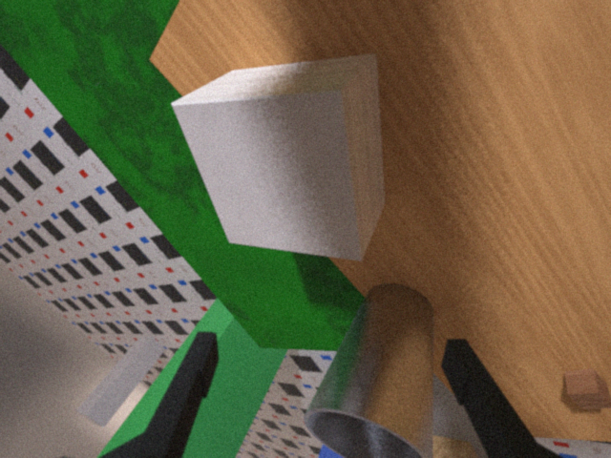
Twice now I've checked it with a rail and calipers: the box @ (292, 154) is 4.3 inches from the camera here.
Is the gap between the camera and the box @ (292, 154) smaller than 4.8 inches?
Yes

